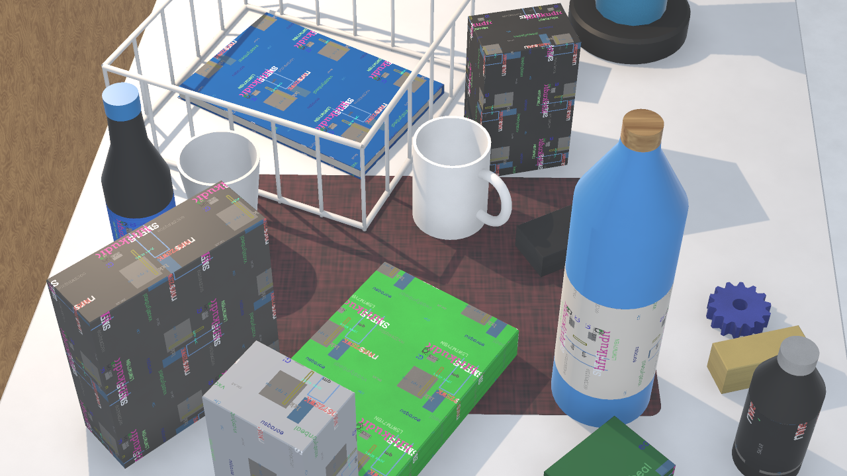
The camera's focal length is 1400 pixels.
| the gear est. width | 2.2 in |
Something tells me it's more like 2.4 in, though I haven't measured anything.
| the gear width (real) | 2.2 in |
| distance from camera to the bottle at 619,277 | 42.4 in |
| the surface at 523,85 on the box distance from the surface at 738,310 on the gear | 11.6 in |
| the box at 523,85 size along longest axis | 6.7 in |
